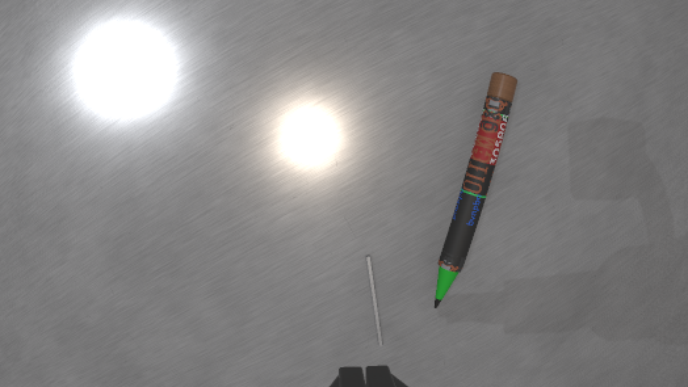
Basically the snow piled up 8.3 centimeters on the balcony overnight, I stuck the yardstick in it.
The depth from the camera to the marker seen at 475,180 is 21.4 centimeters.
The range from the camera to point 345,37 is 20.2 centimeters.
